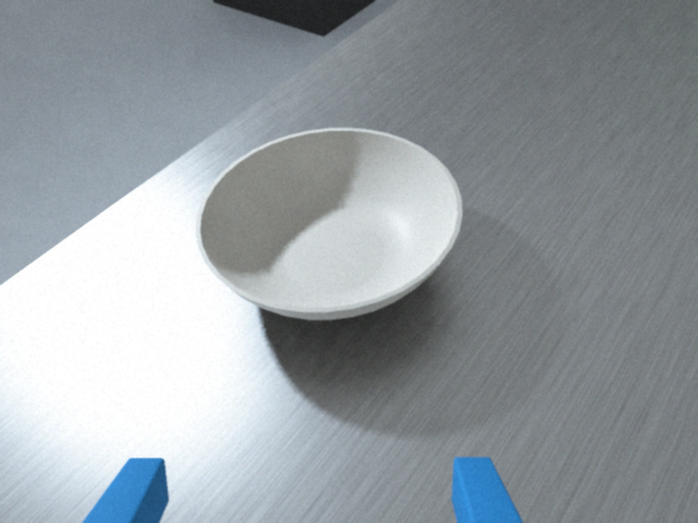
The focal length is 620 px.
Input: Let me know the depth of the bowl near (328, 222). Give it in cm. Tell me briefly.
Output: I'd estimate 42.2 centimetres.
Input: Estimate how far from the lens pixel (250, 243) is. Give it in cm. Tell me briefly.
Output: Maybe 40.2 centimetres.
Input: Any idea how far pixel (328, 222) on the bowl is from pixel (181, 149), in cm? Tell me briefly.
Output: Estimated: 137.5 centimetres.
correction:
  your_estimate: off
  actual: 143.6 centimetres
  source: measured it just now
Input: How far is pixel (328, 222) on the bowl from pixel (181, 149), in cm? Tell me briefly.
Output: It's 143.6 centimetres.
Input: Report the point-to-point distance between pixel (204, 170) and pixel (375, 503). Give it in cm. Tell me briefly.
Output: It comes to 30.3 centimetres.
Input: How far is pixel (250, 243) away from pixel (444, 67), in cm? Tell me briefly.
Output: Straight line: 27.9 centimetres.
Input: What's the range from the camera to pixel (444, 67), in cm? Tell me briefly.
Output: Depth: 57.7 centimetres.
